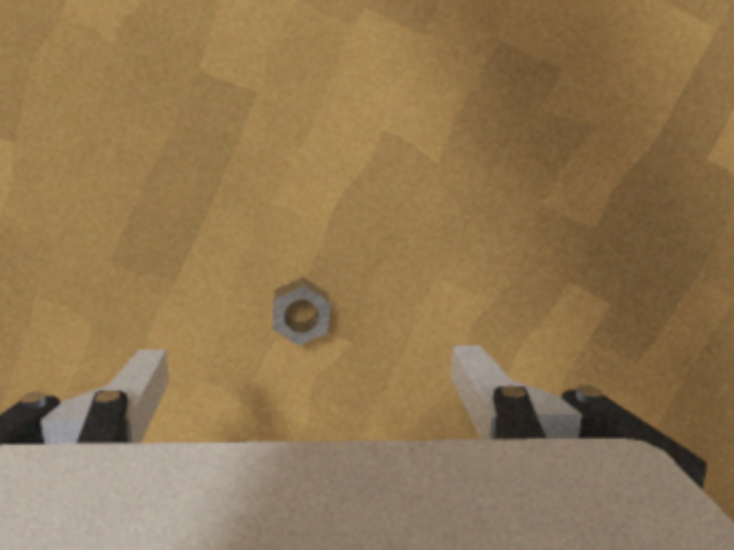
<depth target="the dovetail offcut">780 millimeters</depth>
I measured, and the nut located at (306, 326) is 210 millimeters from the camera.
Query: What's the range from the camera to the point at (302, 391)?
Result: 224 millimeters
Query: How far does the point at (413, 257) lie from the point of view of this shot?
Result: 214 millimeters
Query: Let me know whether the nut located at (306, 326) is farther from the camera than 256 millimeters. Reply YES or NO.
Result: NO
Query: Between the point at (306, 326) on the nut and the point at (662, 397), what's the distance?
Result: 147 millimeters
